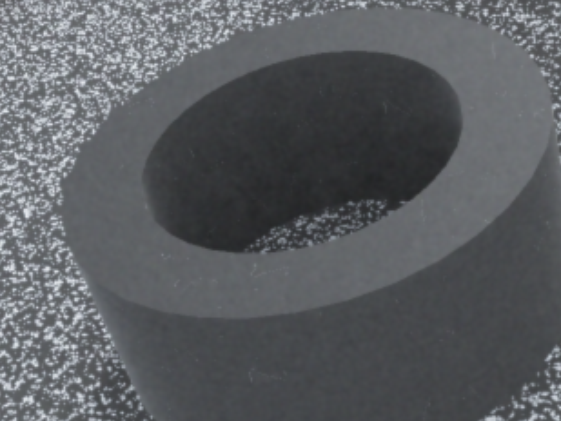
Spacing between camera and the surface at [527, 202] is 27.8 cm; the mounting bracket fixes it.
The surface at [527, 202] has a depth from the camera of 27.8 cm.
